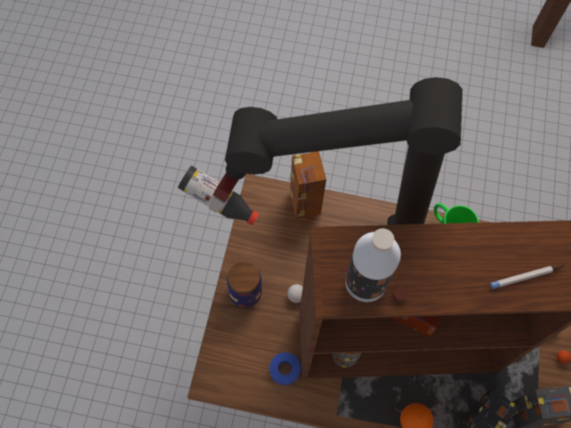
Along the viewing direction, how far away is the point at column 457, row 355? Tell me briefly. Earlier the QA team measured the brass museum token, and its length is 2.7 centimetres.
160.3 centimetres.
